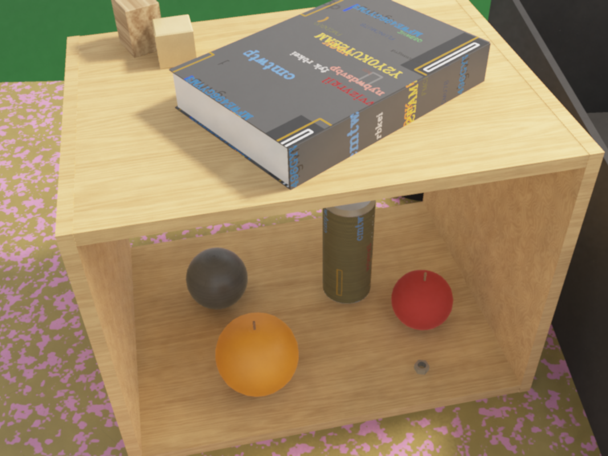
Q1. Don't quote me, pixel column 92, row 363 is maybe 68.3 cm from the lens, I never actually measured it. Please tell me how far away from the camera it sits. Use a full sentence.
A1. The z-distance from the camera to pixel column 92, row 363 is 75.9 cm.

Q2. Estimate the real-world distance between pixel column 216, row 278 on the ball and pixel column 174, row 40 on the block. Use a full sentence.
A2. A straight line from pixel column 216, row 278 on the ball to pixel column 174, row 40 on the block would be 25 cm long.

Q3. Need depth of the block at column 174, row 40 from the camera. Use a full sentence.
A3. The distance between the lens and the block at column 174, row 40 is 62.4 cm.

